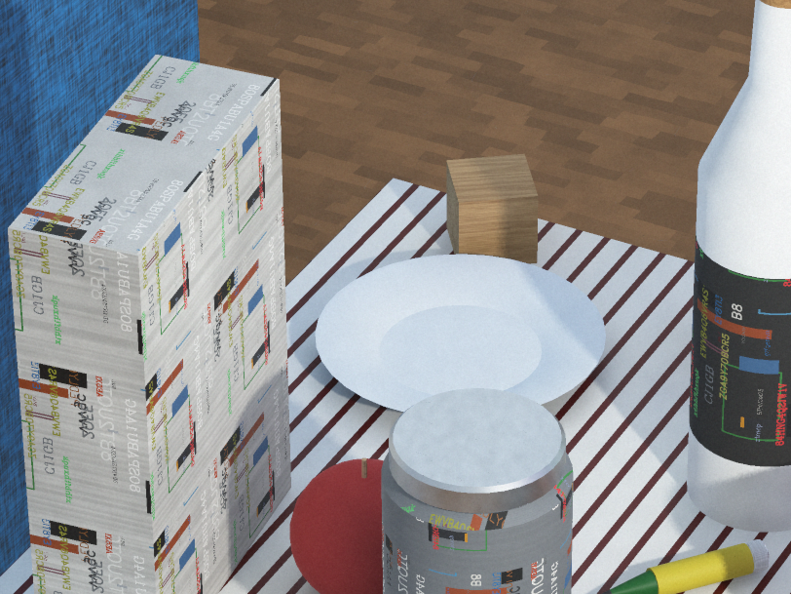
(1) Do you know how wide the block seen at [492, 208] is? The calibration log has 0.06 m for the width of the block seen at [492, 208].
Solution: 0.06 m
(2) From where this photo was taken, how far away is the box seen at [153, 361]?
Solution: Approximately 2.37 m
